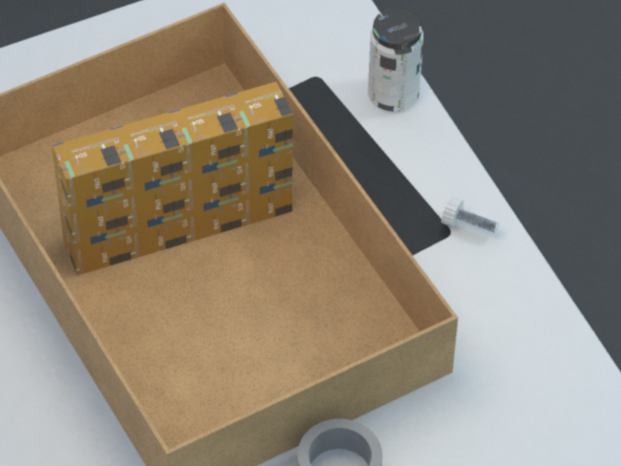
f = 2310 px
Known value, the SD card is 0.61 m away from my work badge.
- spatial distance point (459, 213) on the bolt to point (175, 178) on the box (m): 0.39
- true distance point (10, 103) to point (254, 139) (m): 0.36
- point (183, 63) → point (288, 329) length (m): 0.45
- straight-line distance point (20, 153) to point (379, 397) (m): 0.63
